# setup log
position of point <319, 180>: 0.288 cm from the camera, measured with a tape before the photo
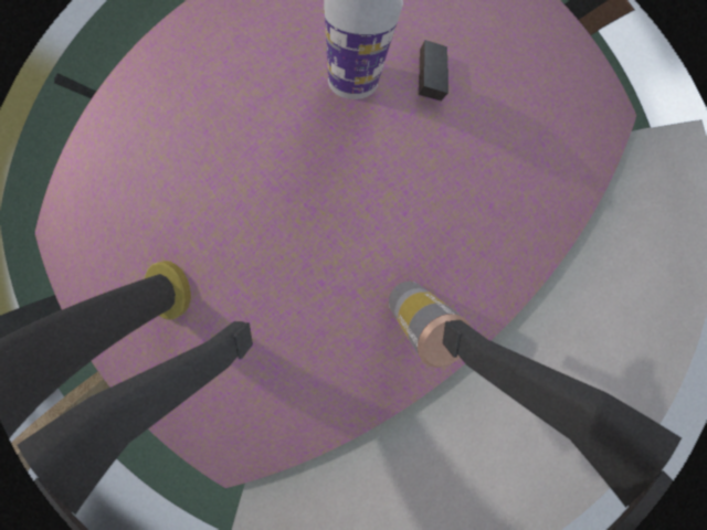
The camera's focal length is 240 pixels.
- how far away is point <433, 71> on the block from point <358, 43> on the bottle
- 0.152 metres.
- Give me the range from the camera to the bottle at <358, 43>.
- 0.156 metres.
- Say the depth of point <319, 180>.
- I think there's been a mix-up: it looks like 0.288 metres, not 0.288 cm.
